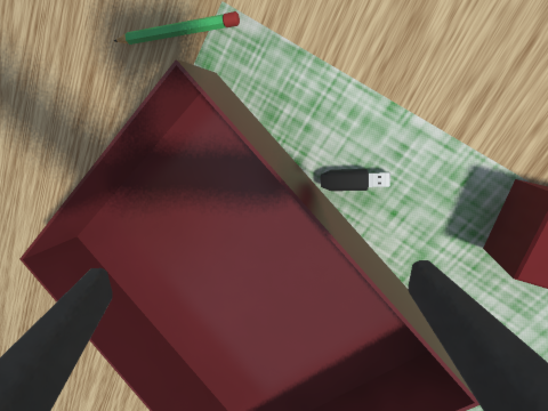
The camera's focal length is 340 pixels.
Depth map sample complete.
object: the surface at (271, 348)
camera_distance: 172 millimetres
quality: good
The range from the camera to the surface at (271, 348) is 172 millimetres.
